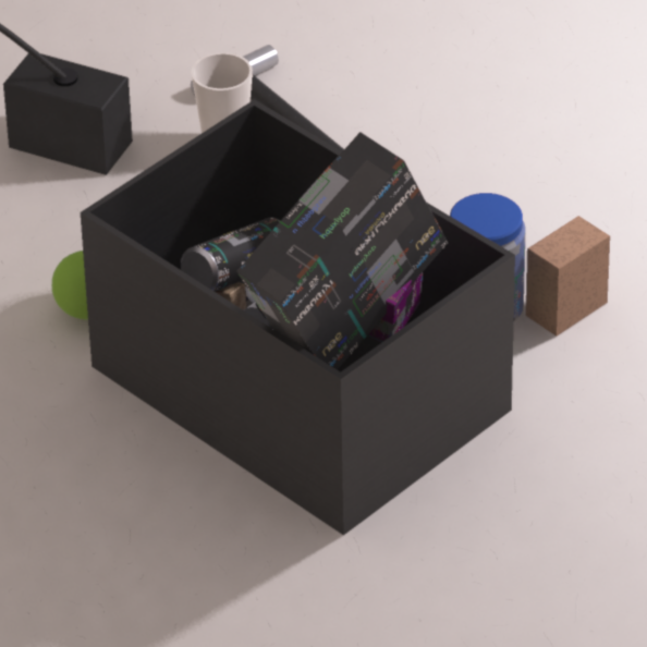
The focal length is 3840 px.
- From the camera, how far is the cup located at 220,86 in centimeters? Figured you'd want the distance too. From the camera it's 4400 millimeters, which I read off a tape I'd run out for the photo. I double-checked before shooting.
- 440cm
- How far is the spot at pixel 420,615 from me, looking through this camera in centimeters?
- 386cm
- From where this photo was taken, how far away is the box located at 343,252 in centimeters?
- 380cm
